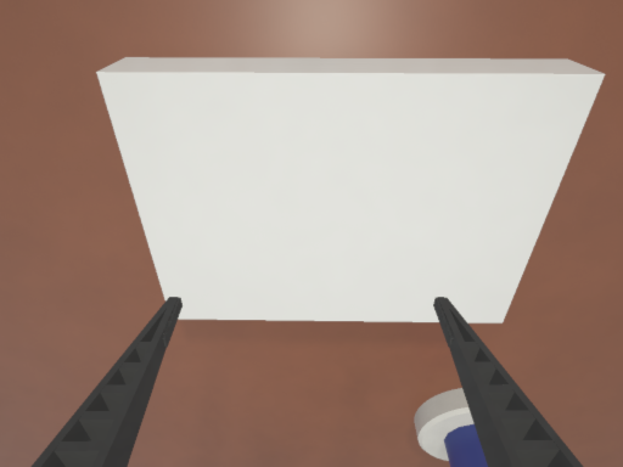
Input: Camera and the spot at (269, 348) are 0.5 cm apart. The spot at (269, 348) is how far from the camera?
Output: I think there's been a mix-up: it looks like 30.1 cm, not 0.5 cm.
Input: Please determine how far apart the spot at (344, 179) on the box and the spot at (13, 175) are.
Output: roughly 18.6 cm
